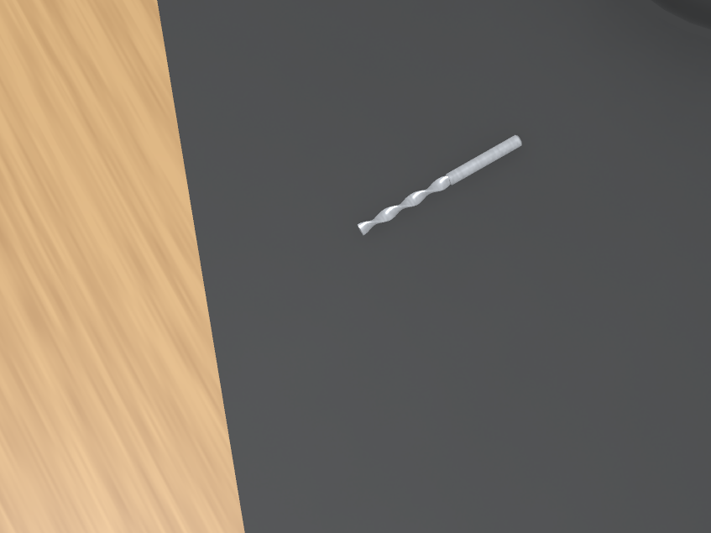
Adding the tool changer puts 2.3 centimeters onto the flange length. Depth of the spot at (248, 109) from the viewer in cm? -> Estimated at 61.6 centimeters.
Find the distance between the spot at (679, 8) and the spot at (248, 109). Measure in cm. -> Looks like 13.6 centimeters.
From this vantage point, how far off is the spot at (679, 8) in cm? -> Looks like 61.7 centimeters.
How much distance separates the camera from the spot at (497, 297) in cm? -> 59.9 centimeters or so.
